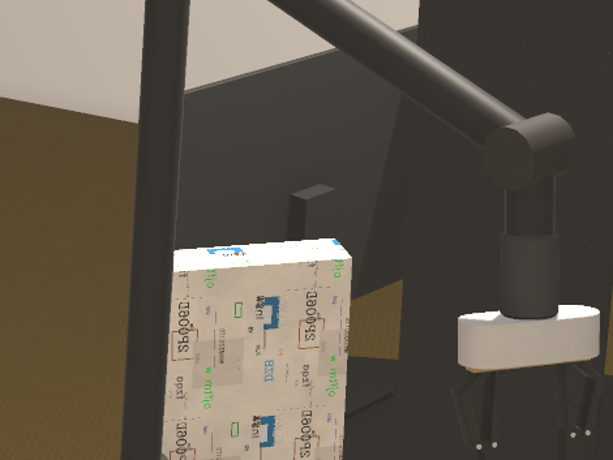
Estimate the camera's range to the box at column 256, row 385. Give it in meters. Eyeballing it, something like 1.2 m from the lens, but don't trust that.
2.3 m
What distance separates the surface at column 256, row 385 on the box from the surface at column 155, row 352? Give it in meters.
0.17 m
